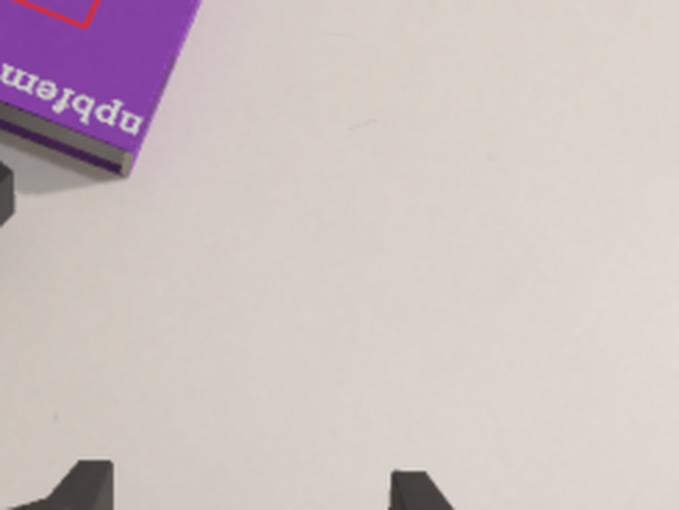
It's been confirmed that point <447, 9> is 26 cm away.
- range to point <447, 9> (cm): 26
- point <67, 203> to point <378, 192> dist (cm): 7.6
